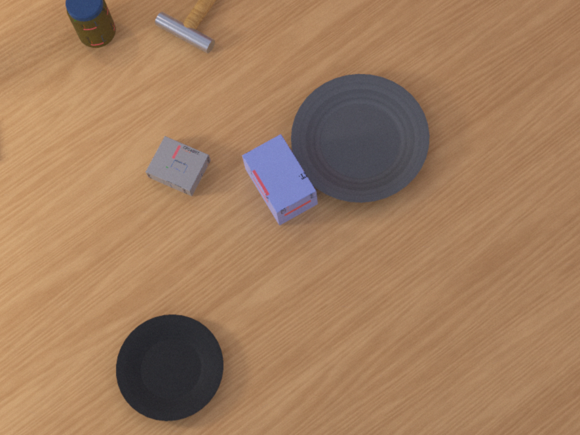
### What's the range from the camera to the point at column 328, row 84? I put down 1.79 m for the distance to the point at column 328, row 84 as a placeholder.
roughly 2.13 m

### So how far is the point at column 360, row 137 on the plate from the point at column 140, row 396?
roughly 0.57 m

